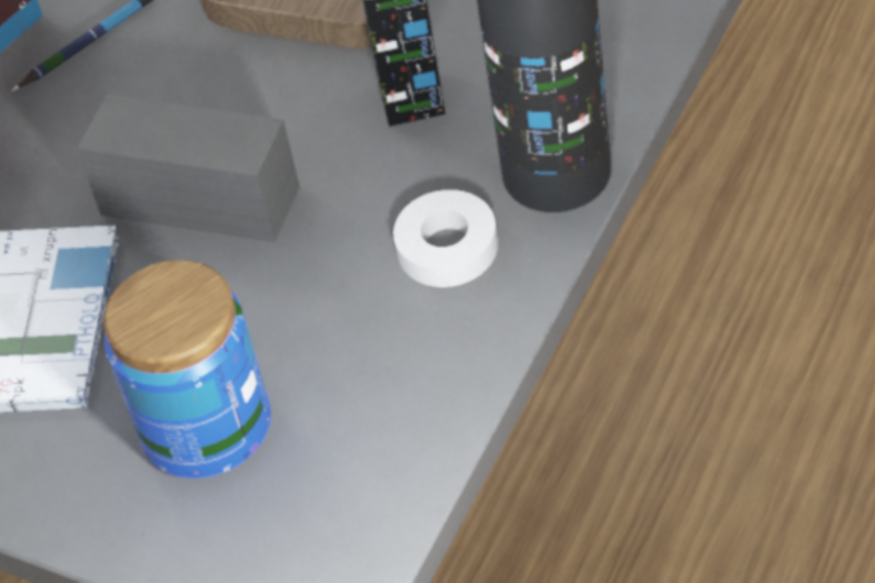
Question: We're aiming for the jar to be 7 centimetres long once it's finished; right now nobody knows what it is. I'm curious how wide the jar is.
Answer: approx. 8 centimetres

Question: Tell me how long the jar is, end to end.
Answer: approx. 14 centimetres

